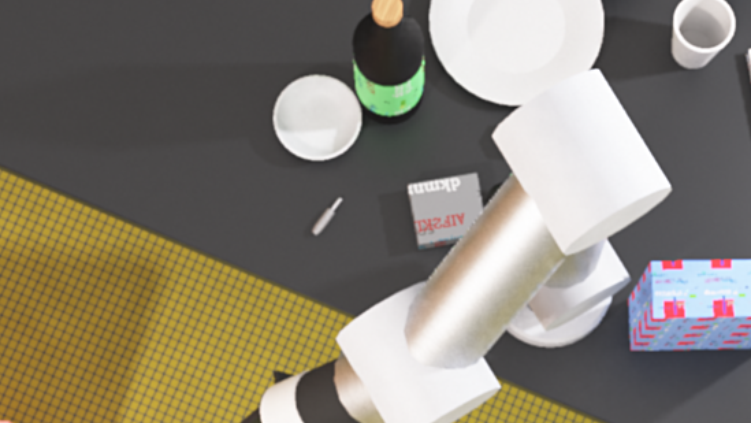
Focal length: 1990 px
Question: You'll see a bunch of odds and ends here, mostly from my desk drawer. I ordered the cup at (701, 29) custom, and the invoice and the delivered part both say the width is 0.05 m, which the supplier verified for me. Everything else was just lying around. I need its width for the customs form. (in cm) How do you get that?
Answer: True size ≈ 5.0 cm, as given
There's nothing to calculate: the width is 5.0 cm.
